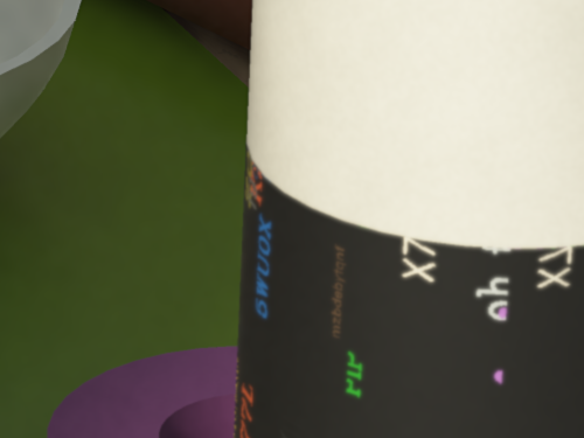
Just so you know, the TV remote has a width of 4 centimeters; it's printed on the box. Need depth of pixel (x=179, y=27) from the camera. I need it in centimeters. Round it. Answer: 89 centimeters.
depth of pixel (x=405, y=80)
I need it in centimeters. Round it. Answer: 51 centimeters.
